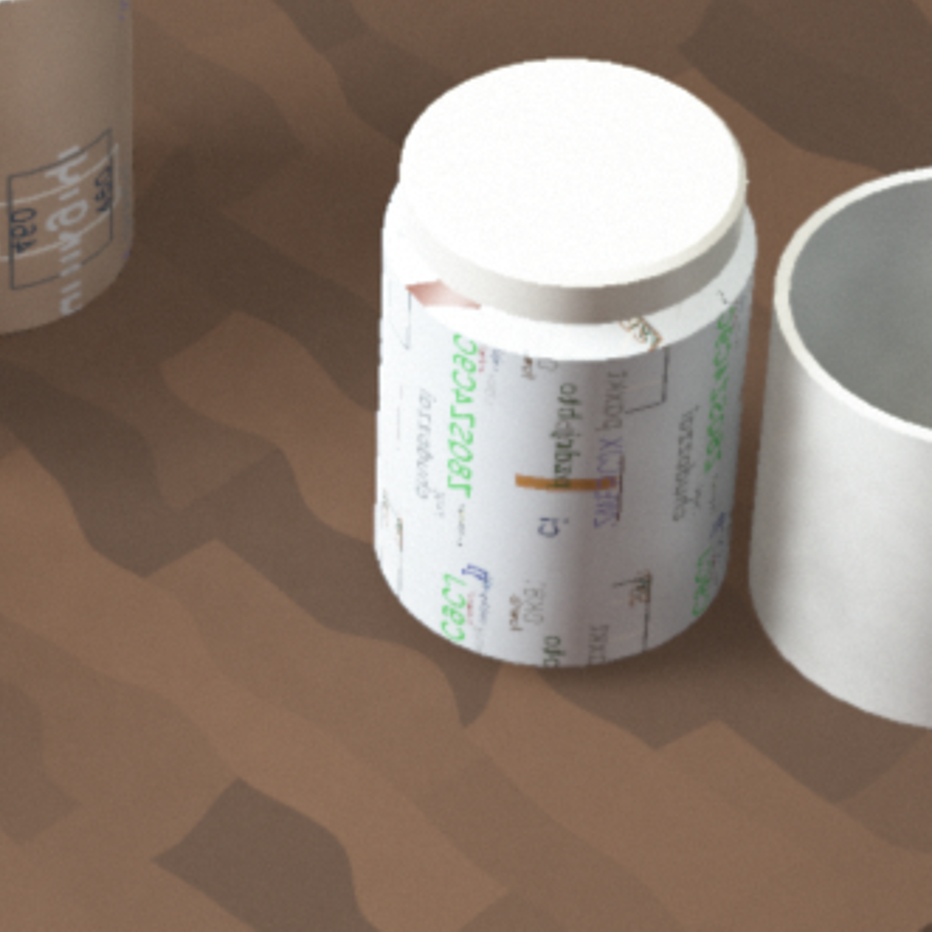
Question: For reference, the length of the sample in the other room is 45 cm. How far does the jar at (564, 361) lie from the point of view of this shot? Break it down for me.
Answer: Physical span ≈ 13.4 cm
Edge pixels: (533, 662), (586, 62)
Span in pixels = √((586 - 533)² + (662 - 62)²) = 602 px
Focal length ≈ 5600 px
Distance = focal length × physical span / span in pixels = 5600 × 13.4 / 602 = 124.7 cm
